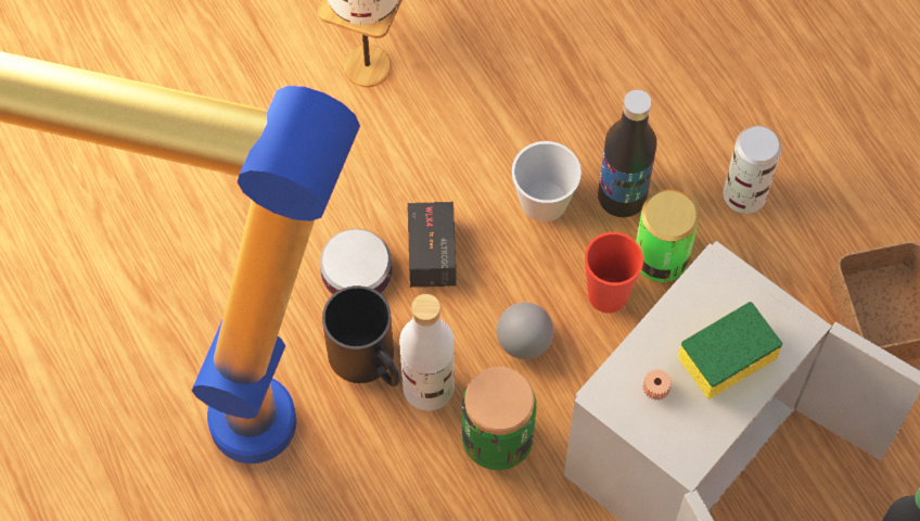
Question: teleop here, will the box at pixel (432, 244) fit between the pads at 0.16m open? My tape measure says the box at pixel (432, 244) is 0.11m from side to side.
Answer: yes

